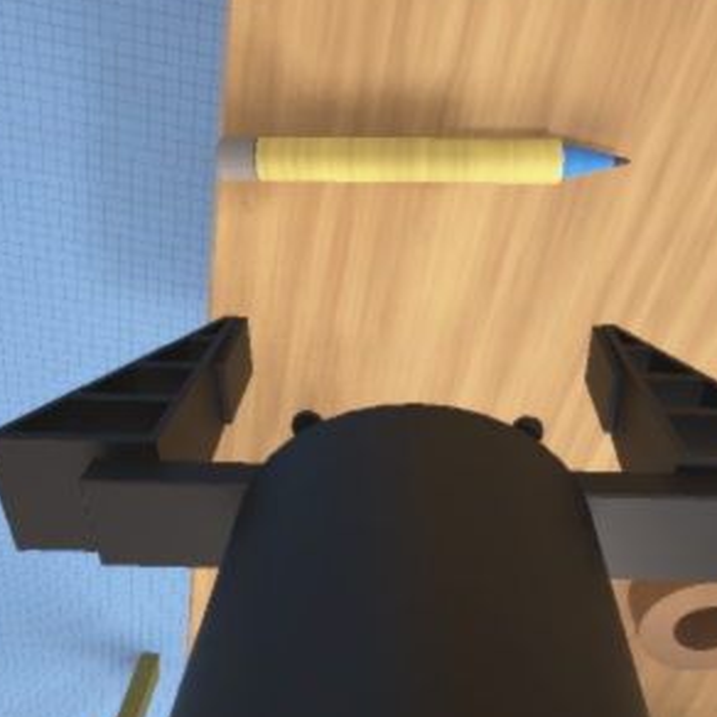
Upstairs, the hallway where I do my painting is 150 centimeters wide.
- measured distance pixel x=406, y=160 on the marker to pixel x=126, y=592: 149 centimeters
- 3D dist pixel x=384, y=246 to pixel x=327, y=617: 18 centimeters
